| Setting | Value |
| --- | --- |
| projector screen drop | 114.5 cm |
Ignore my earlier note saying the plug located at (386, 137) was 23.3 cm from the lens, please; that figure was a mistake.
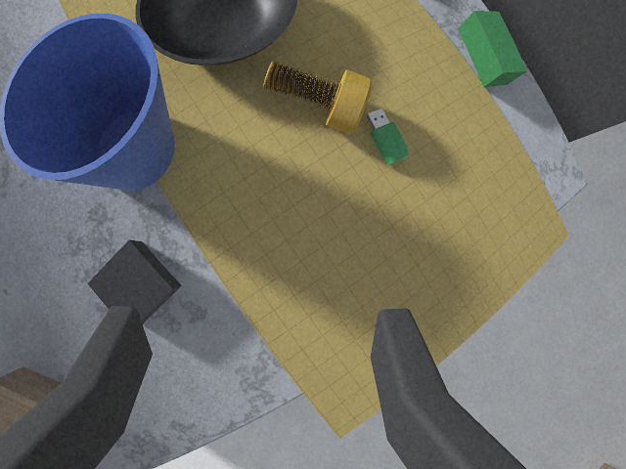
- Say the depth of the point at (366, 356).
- 23.3 cm
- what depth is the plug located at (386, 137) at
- 23.4 cm
